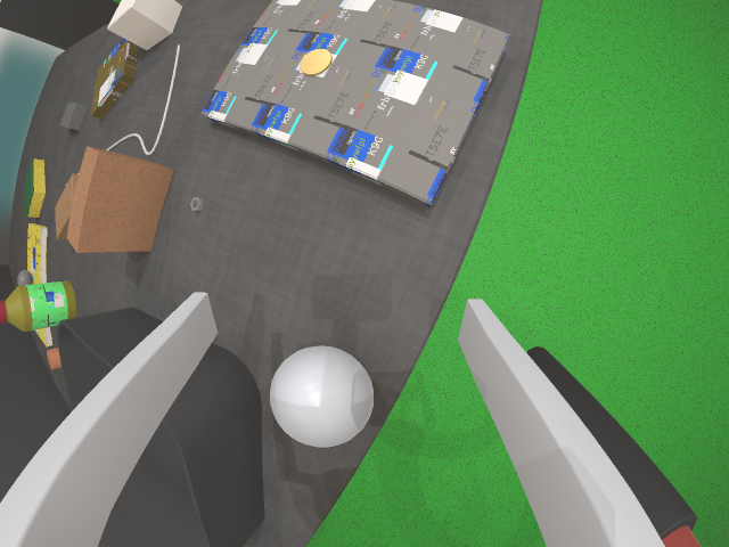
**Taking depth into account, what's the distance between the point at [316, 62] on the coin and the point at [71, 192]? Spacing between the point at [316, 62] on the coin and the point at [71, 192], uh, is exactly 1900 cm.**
I think there's been a mix-up: it looks like 33.5 cm, not 1900 cm.

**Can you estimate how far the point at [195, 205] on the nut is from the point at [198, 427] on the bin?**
Just about 15.8 cm.

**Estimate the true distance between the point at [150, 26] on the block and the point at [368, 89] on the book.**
29.4 cm

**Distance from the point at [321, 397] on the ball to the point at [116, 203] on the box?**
They're about 20.3 cm apart.

